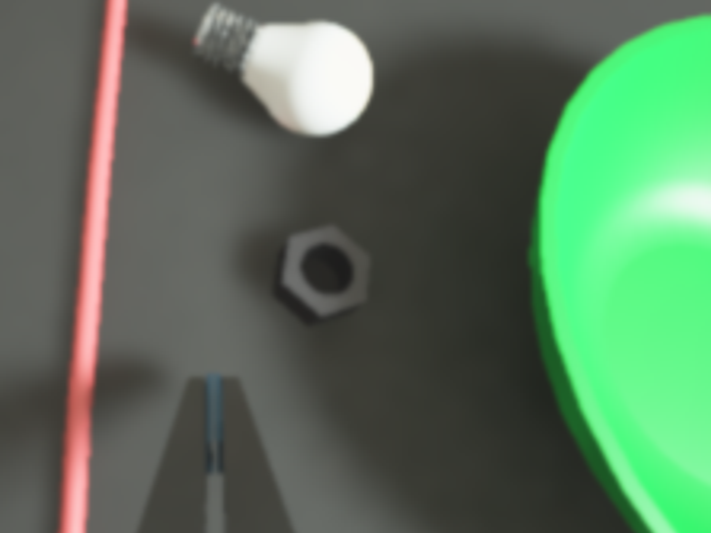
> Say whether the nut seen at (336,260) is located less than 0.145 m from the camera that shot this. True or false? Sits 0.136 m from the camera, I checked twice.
true
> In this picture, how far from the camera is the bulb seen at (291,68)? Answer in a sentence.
The camera is 0.13 m from the bulb seen at (291,68).
